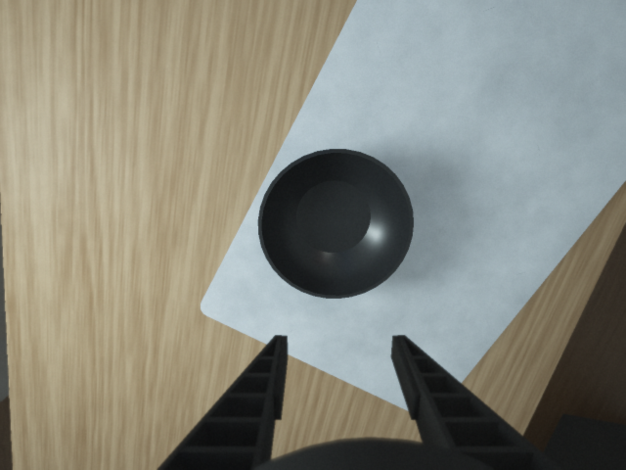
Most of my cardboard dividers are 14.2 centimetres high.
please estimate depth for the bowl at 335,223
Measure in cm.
~32 centimetres
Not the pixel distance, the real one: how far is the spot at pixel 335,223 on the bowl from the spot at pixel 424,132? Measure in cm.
~10.6 centimetres
